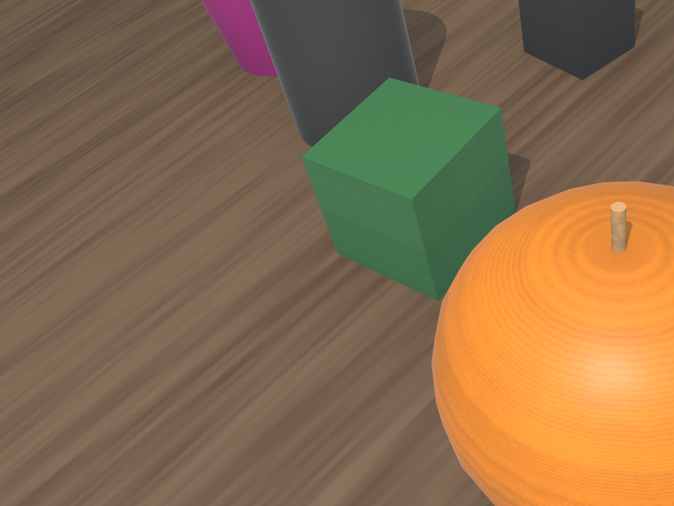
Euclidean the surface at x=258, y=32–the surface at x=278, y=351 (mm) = 154
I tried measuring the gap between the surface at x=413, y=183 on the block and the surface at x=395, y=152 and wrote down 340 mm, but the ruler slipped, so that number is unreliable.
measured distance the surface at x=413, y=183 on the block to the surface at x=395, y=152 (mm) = 15
